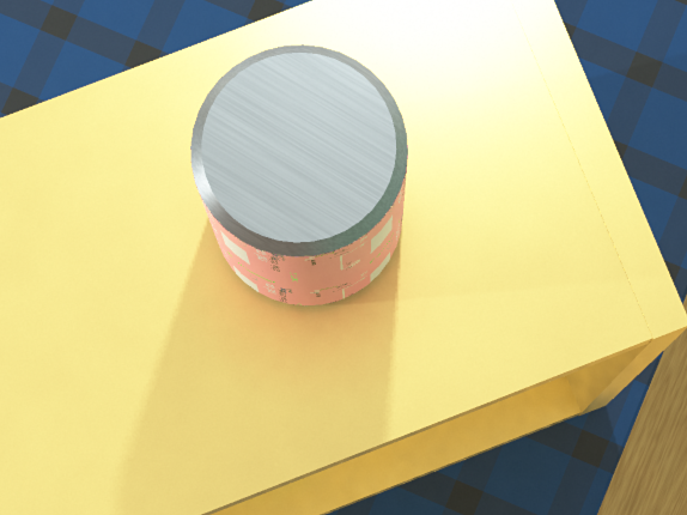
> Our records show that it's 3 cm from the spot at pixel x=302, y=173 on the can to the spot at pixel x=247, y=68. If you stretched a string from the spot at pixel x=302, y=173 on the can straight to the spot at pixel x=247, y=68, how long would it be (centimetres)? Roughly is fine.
As the crow flies, the spot at pixel x=302, y=173 on the can to the spot at pixel x=247, y=68 is 3 cm.
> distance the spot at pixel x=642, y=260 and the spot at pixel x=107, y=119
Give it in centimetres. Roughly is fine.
From the spot at pixel x=642, y=260 to the spot at pixel x=107, y=119 it is 16 cm.
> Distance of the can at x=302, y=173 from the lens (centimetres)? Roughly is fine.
The camera is separated from the can at x=302, y=173 by 49 cm.
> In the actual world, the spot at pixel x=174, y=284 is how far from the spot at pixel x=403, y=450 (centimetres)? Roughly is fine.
From the spot at pixel x=174, y=284 to the spot at pixel x=403, y=450 it is 21 cm.
